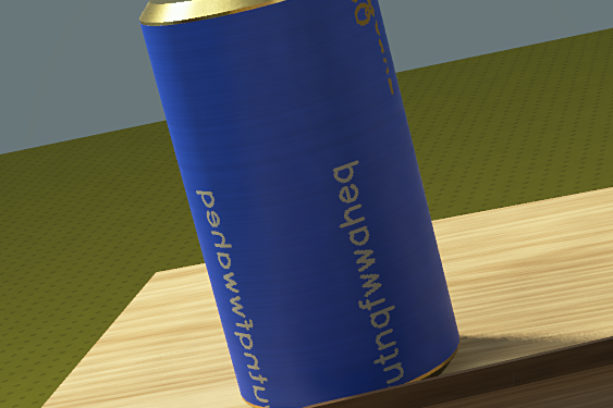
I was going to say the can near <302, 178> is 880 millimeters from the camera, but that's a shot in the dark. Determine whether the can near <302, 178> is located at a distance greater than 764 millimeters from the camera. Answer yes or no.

No.

